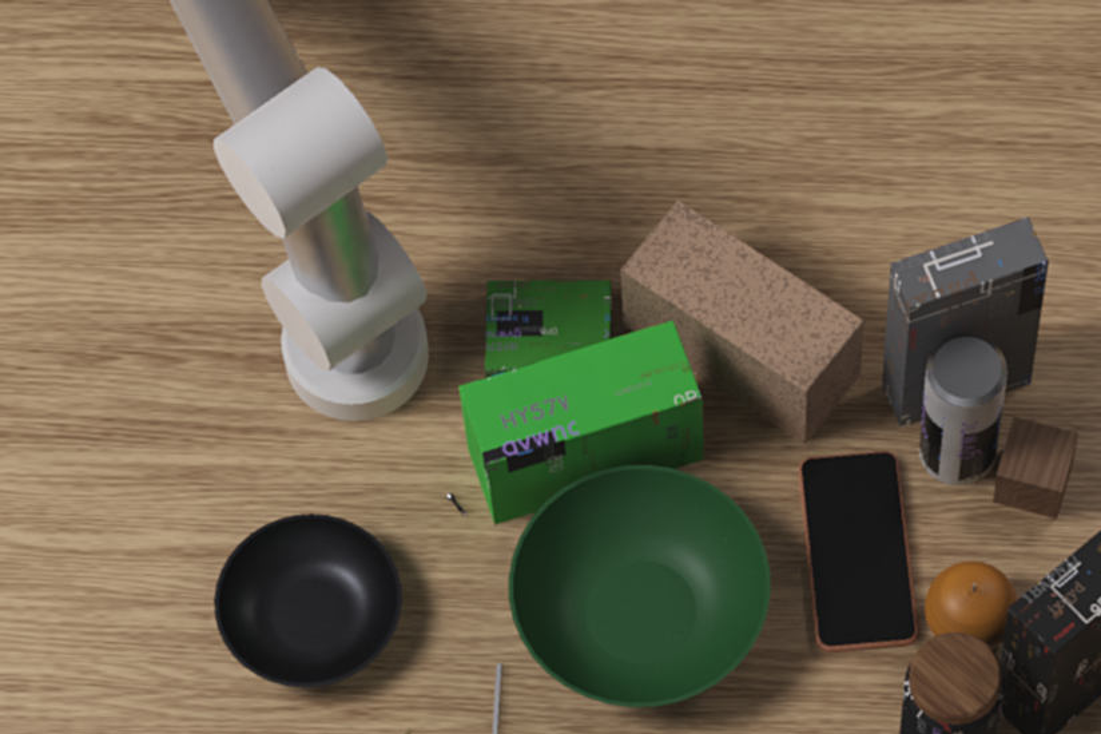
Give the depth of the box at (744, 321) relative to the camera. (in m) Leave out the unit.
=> 2.84
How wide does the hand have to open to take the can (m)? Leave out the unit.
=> 0.05
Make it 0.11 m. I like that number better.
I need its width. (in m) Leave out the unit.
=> 0.05
